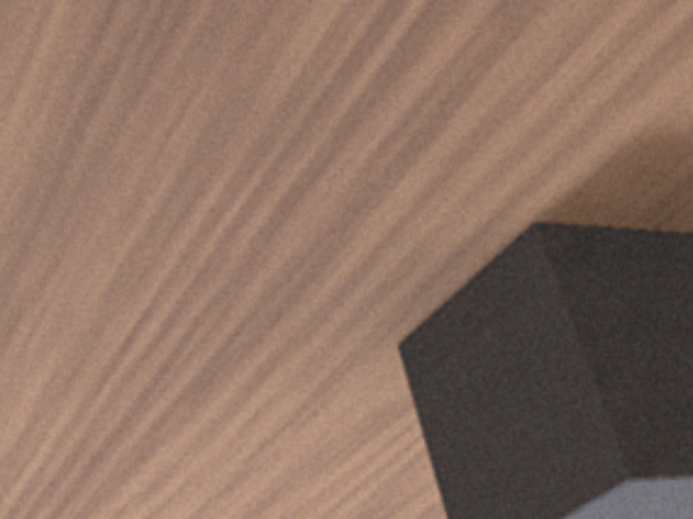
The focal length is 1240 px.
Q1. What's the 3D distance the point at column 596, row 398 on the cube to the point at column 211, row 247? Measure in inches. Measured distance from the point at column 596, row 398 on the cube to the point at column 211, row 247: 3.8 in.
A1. 3.8 in

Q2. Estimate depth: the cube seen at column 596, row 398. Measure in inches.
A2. 11.6 in

